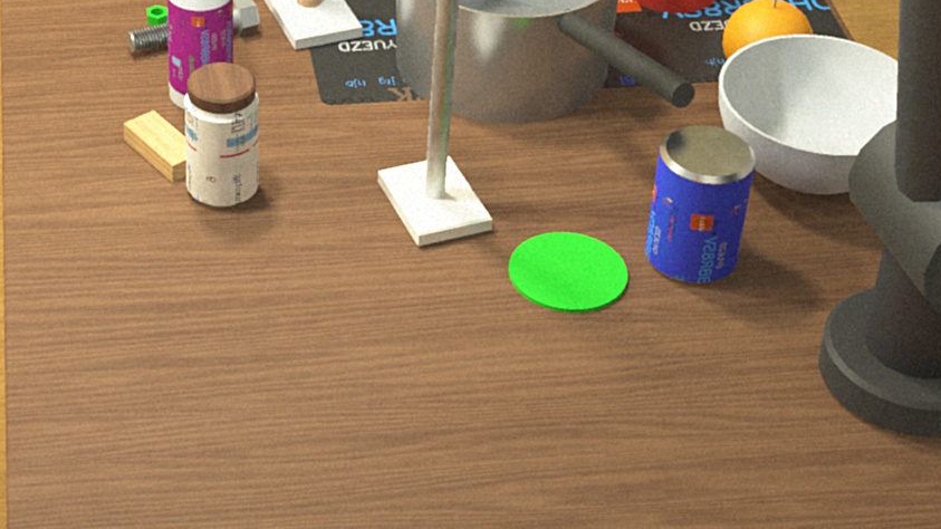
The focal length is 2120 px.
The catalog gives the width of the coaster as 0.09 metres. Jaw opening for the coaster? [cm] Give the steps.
Physical span = 9.0 cm (from the question)
So the width is 9.0 cm.
